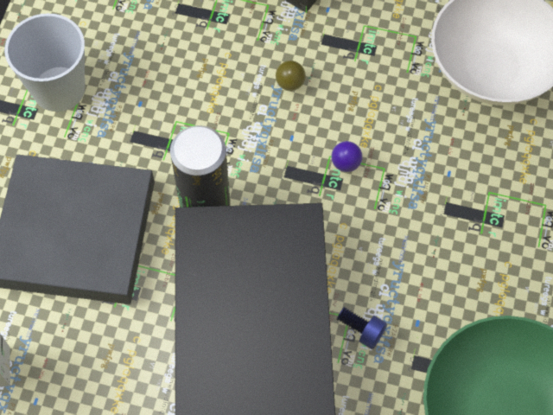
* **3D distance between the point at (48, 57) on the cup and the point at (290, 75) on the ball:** 268 mm
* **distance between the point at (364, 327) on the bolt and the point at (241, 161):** 230 mm
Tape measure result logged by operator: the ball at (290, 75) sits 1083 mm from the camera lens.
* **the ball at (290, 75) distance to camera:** 1083 mm
